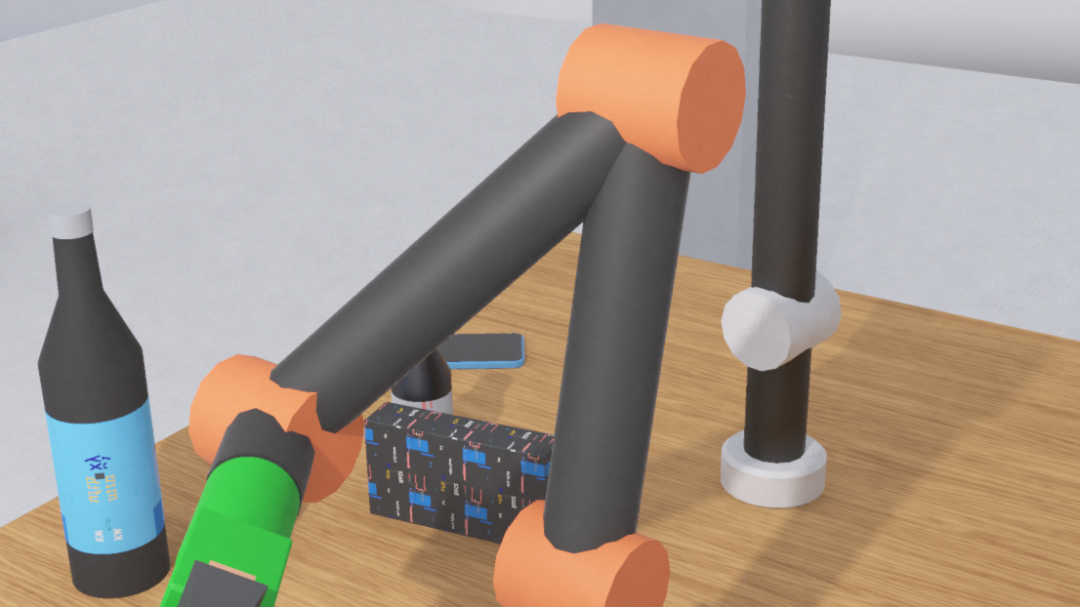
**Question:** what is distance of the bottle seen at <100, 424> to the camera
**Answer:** 109.9cm

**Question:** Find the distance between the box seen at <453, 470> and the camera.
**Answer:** 120.1cm

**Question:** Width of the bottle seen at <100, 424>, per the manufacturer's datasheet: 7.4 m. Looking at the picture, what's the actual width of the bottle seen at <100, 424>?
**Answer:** About 7.4cm, going by the photo. Is 7.4 m a typo?

